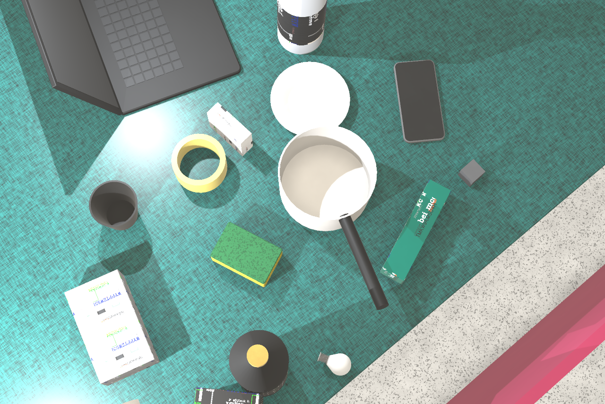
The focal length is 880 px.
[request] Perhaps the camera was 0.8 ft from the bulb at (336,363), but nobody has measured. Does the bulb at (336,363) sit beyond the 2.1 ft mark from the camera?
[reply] yes
